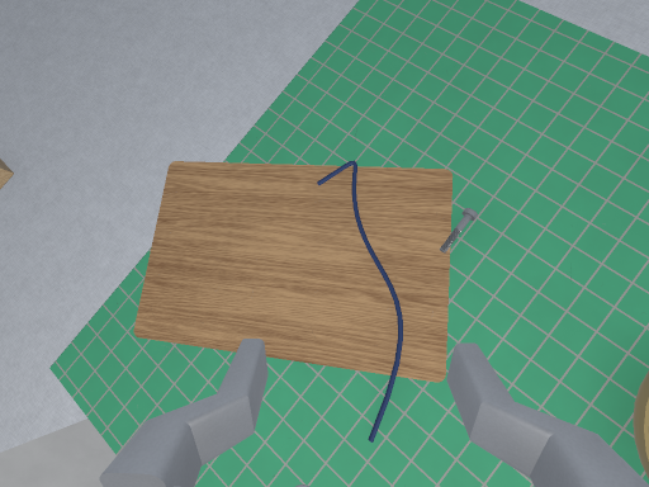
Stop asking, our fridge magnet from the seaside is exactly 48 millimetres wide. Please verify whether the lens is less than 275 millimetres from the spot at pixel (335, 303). No
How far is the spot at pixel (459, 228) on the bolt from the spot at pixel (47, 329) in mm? 1473
